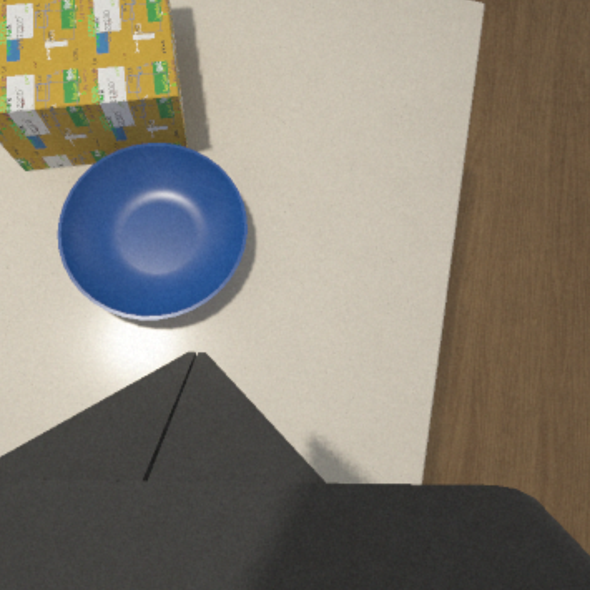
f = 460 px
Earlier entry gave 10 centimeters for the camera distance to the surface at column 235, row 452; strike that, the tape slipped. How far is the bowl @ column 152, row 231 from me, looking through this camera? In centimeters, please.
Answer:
approximately 42.8 centimeters
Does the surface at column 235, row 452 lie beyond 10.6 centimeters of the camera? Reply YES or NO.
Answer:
NO
